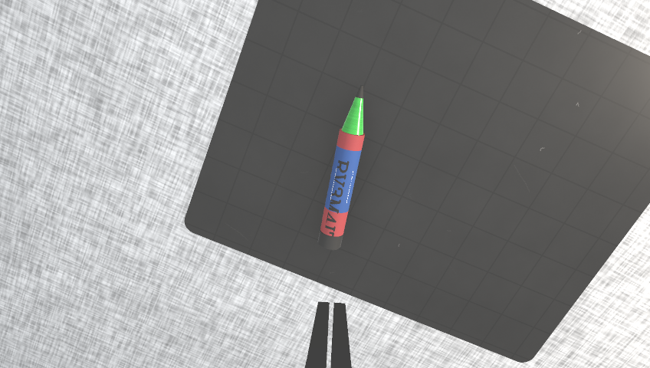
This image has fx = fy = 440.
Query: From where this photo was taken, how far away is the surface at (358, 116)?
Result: Approx. 0.286 m
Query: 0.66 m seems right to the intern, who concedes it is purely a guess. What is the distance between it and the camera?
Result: Approx. 0.286 m
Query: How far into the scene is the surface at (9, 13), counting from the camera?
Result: Approx. 0.29 m
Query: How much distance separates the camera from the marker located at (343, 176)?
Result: Approx. 0.296 m
